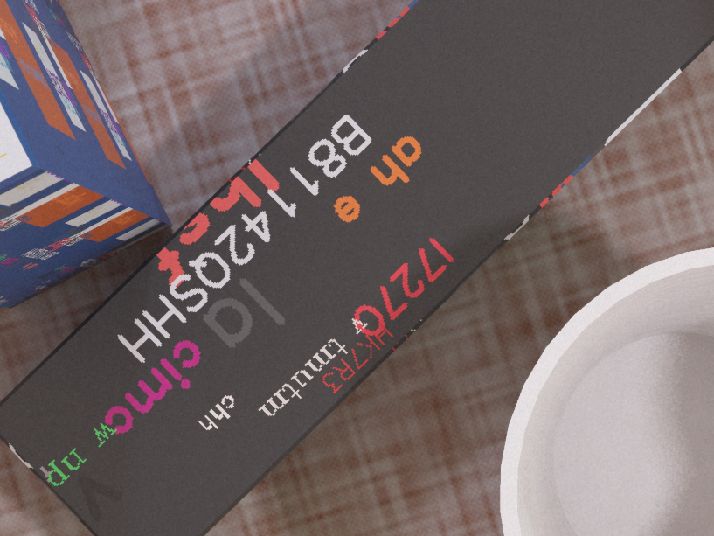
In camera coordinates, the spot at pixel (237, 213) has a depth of 422 millimetres.
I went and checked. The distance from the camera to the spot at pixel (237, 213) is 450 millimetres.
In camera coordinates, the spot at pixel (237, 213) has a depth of 450 millimetres.
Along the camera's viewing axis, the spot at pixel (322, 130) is 450 millimetres out.
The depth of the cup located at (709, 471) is 481 millimetres.
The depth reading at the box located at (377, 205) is 450 millimetres.
